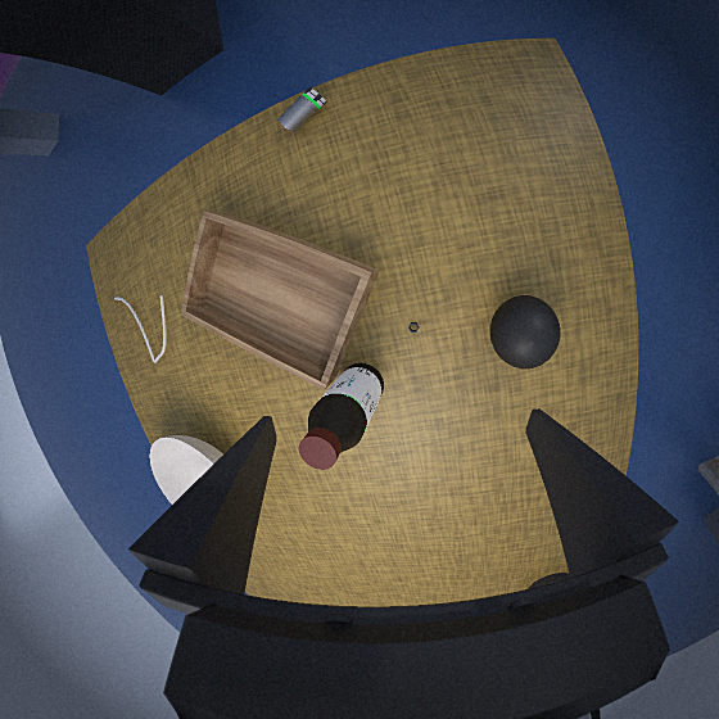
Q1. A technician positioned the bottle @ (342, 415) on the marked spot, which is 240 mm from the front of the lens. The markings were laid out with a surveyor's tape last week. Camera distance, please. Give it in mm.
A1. 240 mm

